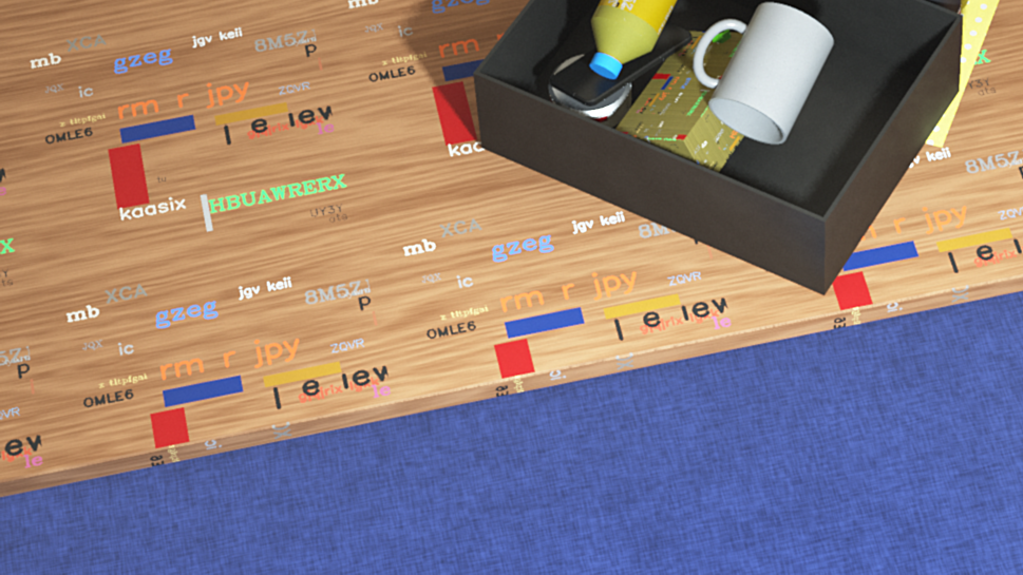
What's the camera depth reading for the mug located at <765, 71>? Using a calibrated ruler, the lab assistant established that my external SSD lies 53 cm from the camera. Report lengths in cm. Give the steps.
Actual size ≈ 12.2 cm
Endpoints: (702, 38), (808, 91)
Size in the image = sqrt((808 - 702)^2 + (91 - 38)^2) = 119 px
Focal length ≈ 3490 px
Distance from the camera = focal length * actual size / size in the image = 3490 * 12.2 / 119 = 357.8 cm
